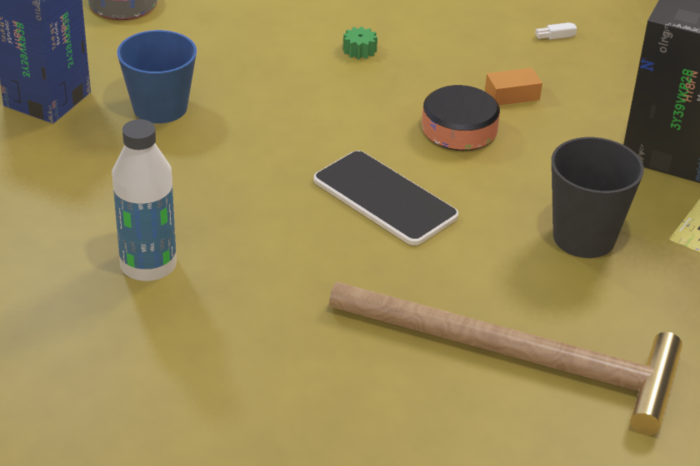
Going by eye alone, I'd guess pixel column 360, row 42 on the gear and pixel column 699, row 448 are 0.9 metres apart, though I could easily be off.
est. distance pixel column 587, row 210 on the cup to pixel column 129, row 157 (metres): 0.4
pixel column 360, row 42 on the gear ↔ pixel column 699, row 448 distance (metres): 0.7
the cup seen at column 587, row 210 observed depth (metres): 1.4
